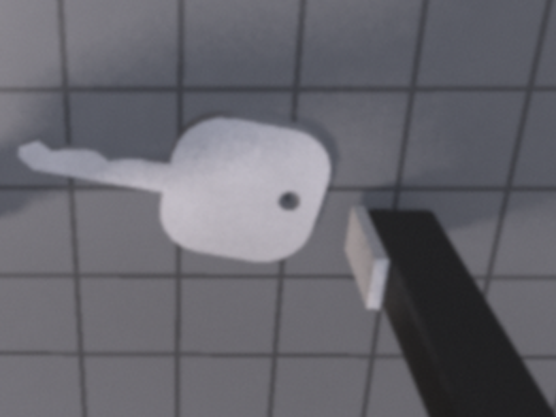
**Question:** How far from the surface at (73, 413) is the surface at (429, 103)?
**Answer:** about 97 millimetres

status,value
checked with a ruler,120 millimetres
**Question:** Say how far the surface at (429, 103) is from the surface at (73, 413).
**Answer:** 120 millimetres

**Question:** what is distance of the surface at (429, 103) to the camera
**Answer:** about 162 millimetres

